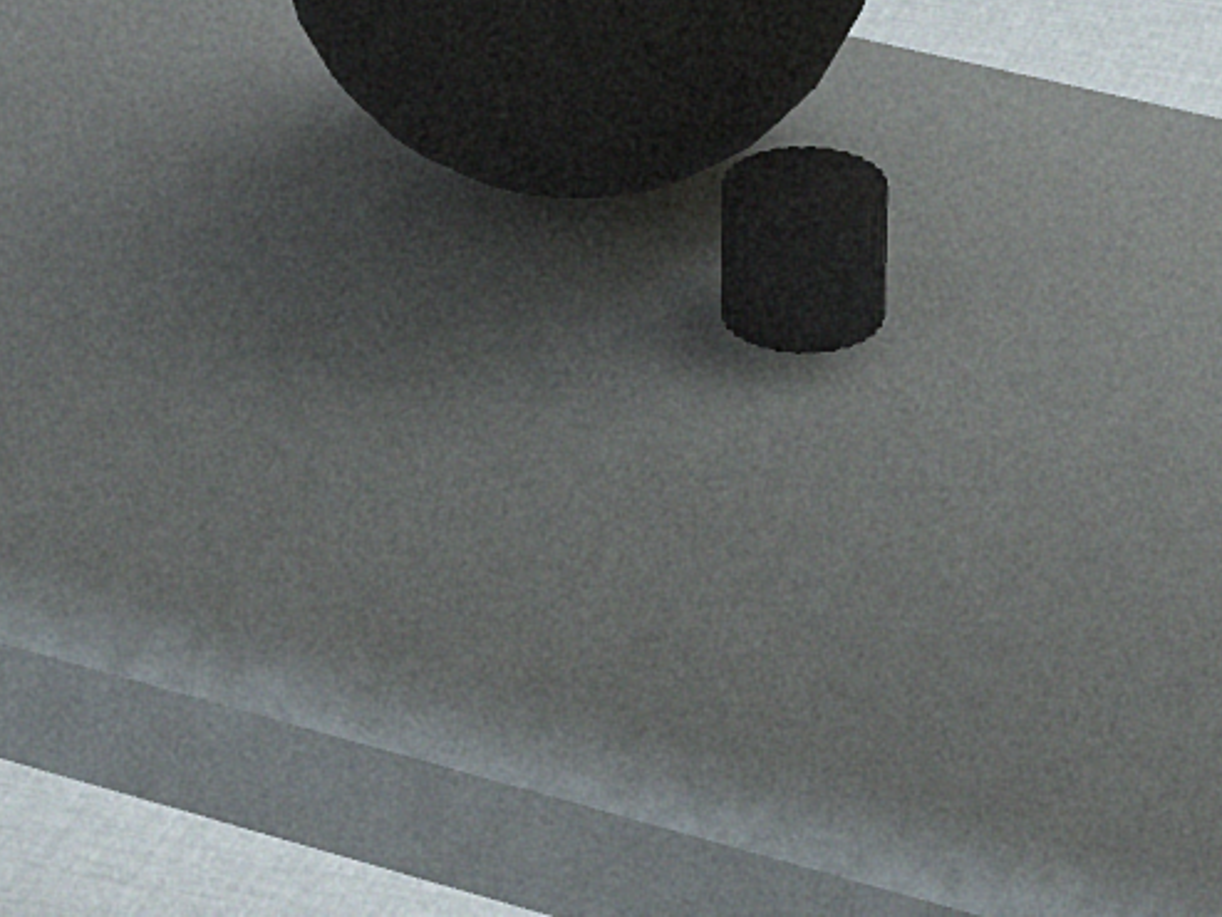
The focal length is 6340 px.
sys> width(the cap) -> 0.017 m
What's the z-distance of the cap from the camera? 0.655 m
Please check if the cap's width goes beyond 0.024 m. no
